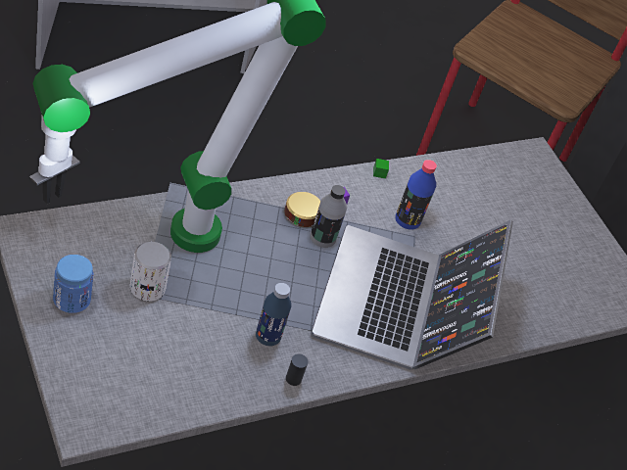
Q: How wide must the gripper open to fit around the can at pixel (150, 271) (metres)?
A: 0.07 m
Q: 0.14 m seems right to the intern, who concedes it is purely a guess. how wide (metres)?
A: 0.07 m
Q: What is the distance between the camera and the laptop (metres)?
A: 2.5 m
